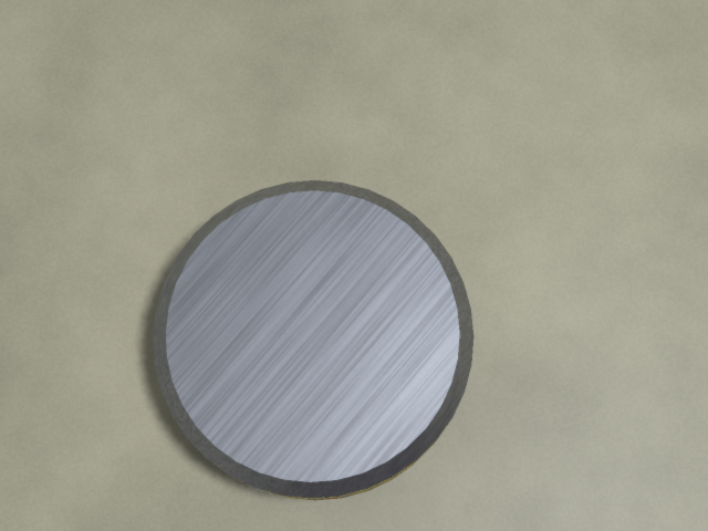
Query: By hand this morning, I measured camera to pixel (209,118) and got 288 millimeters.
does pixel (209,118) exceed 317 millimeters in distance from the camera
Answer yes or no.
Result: No.
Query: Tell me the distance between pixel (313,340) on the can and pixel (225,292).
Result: Straight line: 20 millimeters.
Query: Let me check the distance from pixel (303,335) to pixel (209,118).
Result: I get 65 millimeters.
